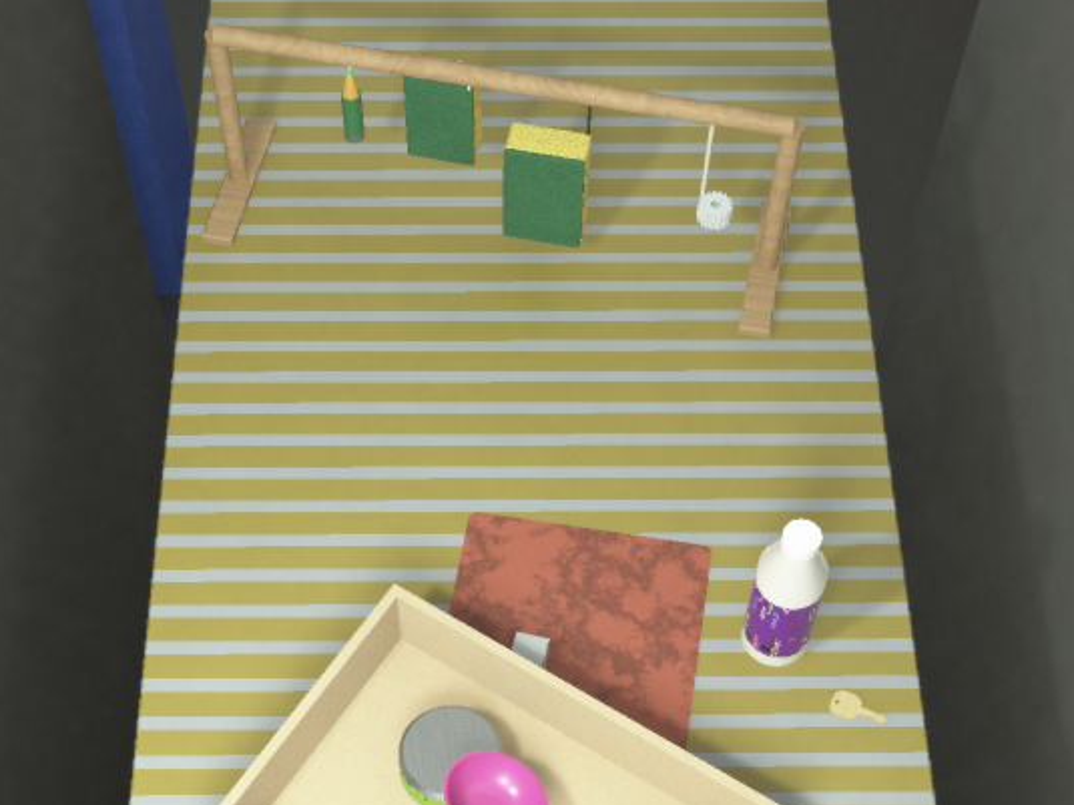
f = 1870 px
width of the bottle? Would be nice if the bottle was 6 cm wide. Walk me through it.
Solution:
Depth ≈ 149.4 cm
Edge pixels: (753, 584), (819, 600)
Size in pixels = √((819 - 753)² + (600 - 584)²) = 68 px
Actual size = depth · size in pixels / focal length = 149.4 · 68 / 1870 = 5.4 cm
